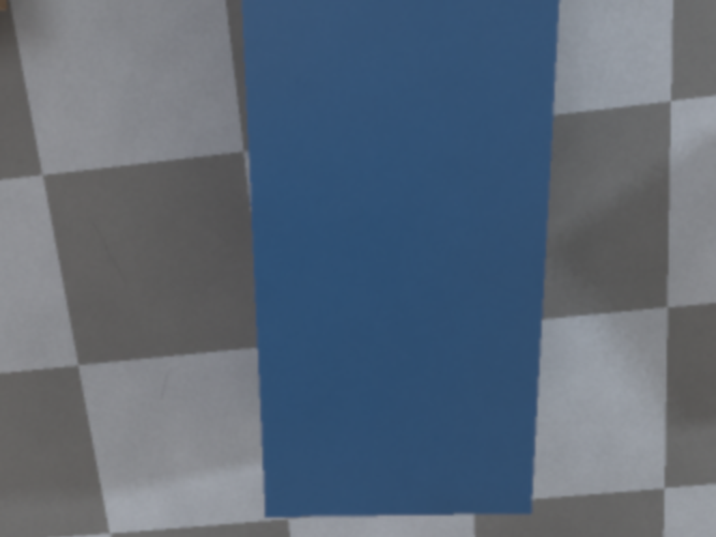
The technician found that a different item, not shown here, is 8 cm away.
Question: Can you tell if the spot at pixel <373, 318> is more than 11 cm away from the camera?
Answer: Yes.

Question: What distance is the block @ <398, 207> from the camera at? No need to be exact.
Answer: 13 cm.

